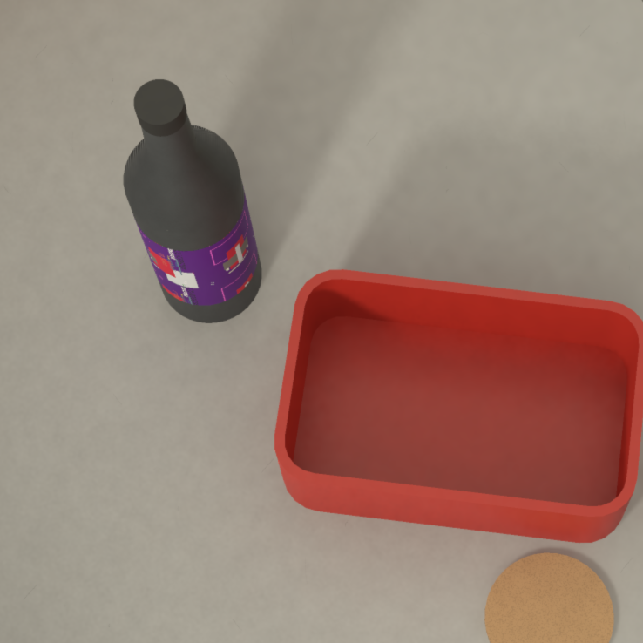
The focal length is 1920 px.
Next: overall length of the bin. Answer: Approx. 0.25 meters.
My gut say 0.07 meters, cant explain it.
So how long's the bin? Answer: Approx. 0.25 meters.
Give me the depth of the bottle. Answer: Approx. 1.23 meters.
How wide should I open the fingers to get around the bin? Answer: Approx. 0.17 meters.
